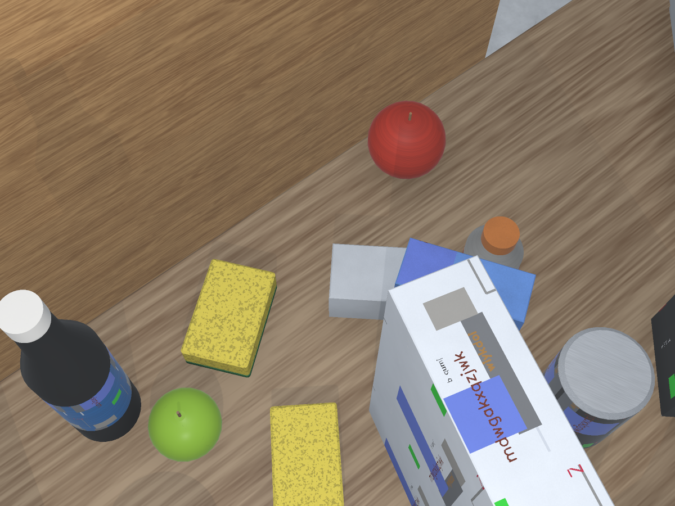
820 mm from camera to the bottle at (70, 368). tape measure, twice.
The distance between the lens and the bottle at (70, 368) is 820 mm.
